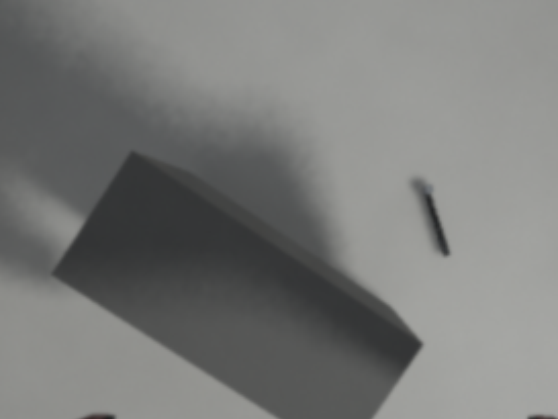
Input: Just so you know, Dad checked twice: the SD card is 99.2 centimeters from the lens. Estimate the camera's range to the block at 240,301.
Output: about 8.9 centimeters
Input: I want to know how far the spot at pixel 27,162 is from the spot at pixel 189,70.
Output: about 6.1 centimeters
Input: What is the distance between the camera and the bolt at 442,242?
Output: about 11.9 centimeters
